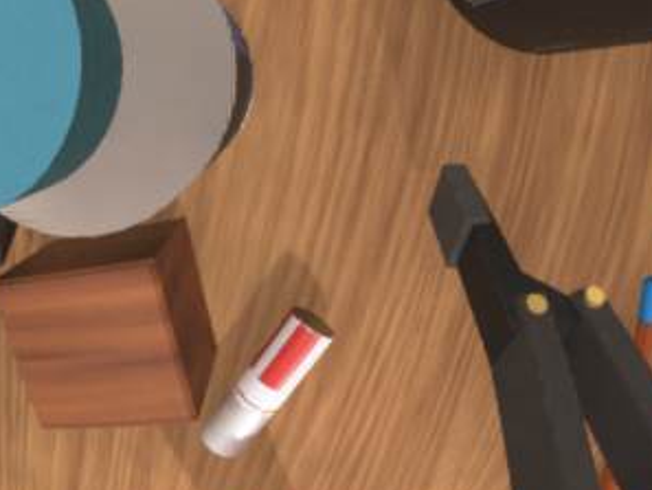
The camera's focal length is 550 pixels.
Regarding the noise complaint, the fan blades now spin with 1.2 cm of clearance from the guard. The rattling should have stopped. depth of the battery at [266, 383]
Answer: 15.1 cm
